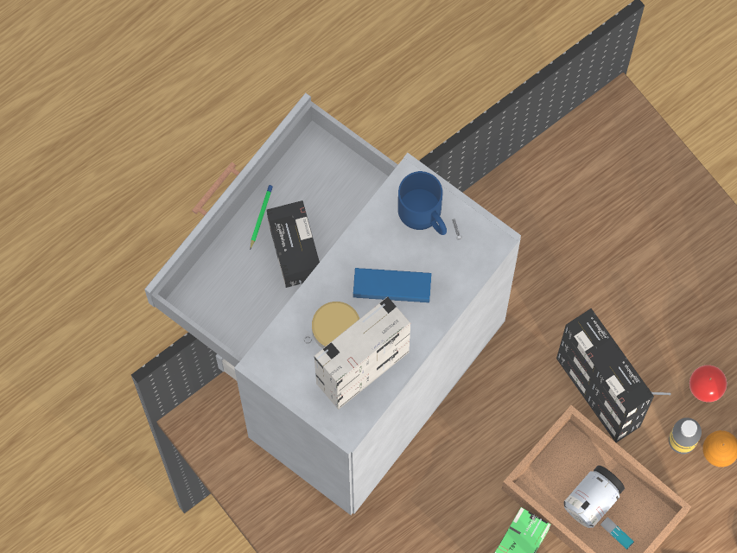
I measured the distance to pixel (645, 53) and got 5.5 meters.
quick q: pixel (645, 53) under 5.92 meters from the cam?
Yes

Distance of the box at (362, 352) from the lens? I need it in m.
Depth: 3.83 meters.

